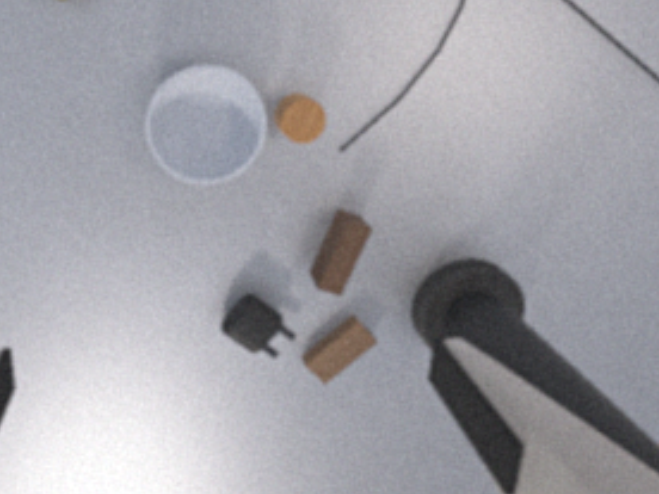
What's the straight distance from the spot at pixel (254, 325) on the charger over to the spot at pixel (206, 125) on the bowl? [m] Around 0.168 m.
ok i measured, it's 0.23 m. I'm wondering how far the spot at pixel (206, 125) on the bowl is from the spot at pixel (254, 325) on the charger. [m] 0.23 m
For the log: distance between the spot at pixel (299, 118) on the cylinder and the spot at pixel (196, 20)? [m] I get 0.141 m.
